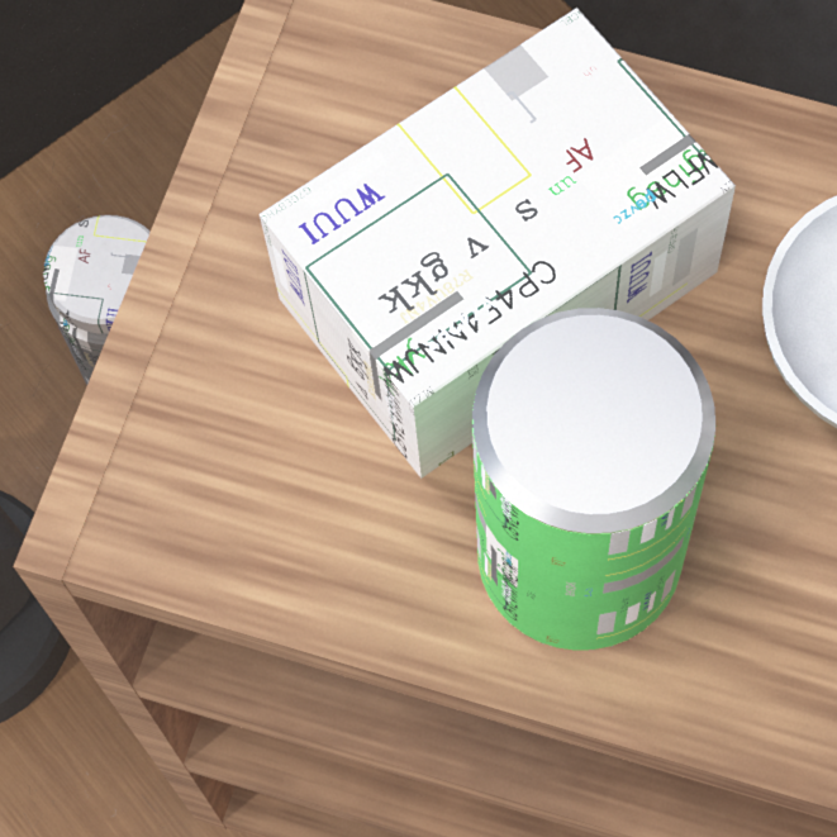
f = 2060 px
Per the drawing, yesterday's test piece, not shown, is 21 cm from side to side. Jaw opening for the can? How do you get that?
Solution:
Depth ≈ 55.7 cm
Endpoints: (475, 479), (704, 479)
Size in the image = 704 - 475 = 229 px
True size = depth * size in the image / focal length = 55.7 * 229 / 2060 = 6.2 cm
